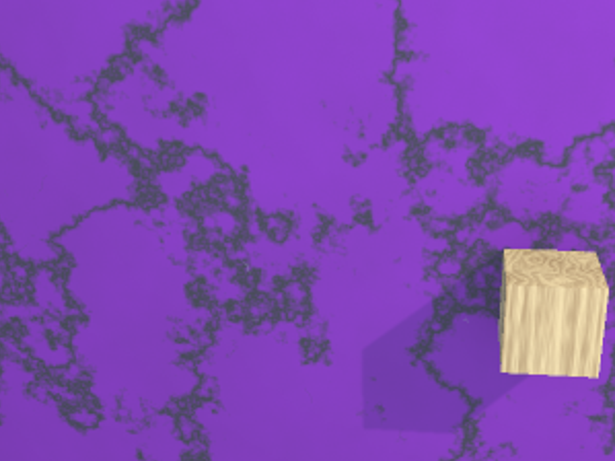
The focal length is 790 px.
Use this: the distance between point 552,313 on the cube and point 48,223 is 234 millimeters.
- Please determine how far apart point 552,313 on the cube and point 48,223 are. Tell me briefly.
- The straight-line distance between point 552,313 on the cube and point 48,223 is 234 millimeters.
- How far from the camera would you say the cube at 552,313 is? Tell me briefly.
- The z-distance from the camera to the cube at 552,313 is 307 millimeters.
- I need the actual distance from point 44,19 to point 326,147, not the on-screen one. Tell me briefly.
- A string stretched from point 44,19 to point 326,147 would measure 129 millimeters.
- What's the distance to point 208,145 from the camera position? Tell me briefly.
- Relative to the camera, point 208,145 sits at a depth of 356 millimeters.
